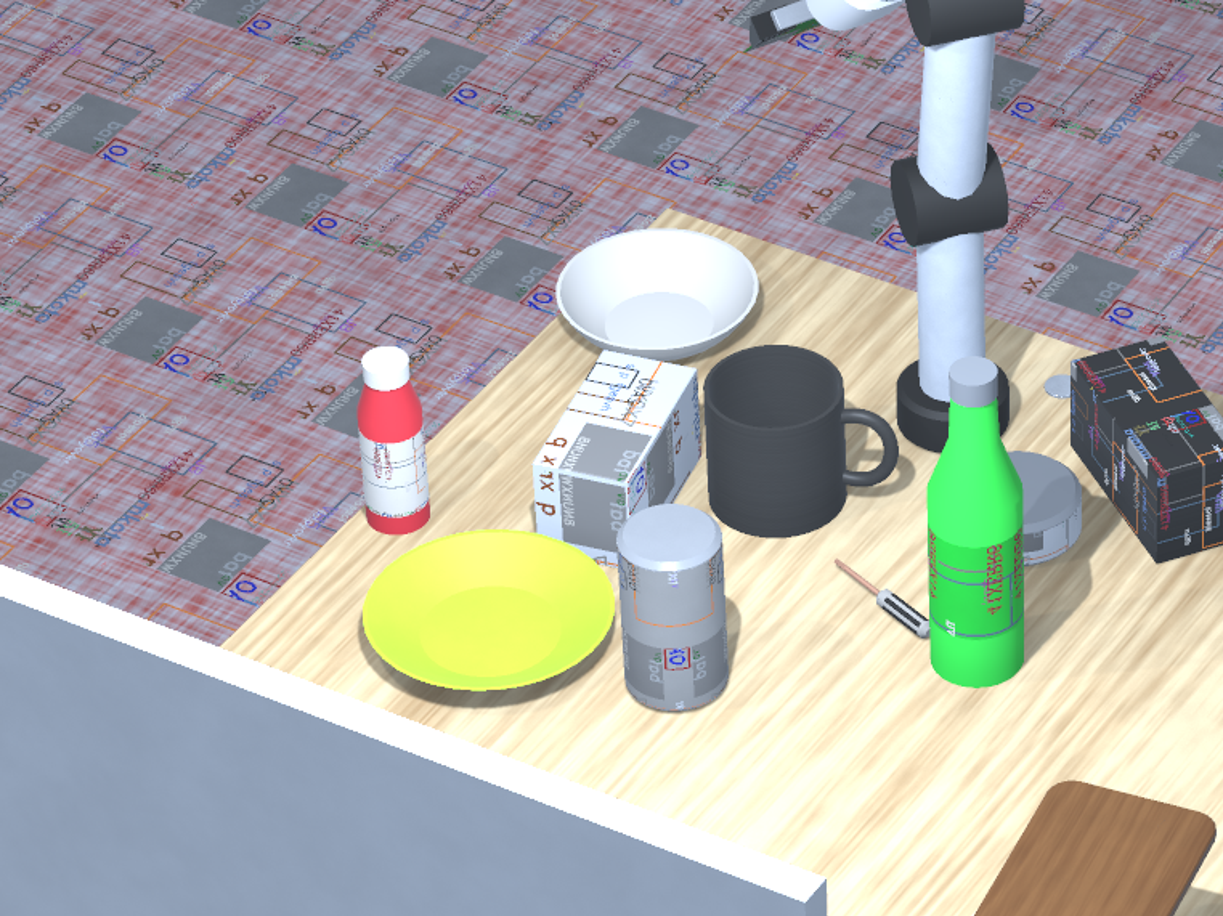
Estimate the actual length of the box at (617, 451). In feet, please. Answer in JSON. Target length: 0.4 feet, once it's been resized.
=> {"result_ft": 0.5}
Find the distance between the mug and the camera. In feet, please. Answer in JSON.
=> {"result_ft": 13.9}
